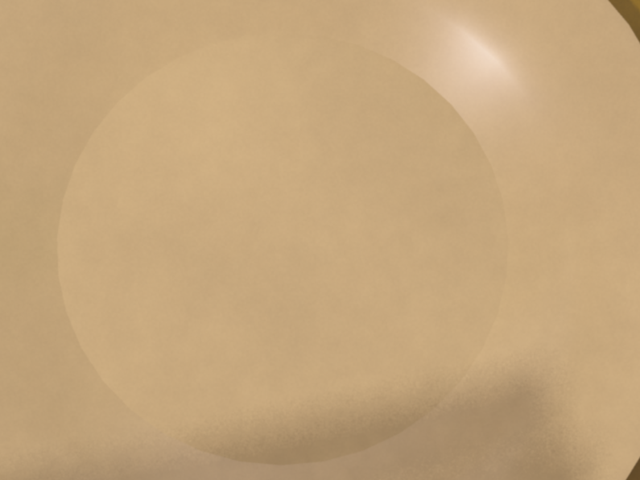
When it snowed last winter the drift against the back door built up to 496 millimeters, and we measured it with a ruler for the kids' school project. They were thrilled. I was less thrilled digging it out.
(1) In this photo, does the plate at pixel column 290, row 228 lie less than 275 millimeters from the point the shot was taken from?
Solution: nope
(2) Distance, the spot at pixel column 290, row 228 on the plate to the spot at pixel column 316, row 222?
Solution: around 7 millimeters
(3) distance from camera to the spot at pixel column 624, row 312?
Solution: around 316 millimeters
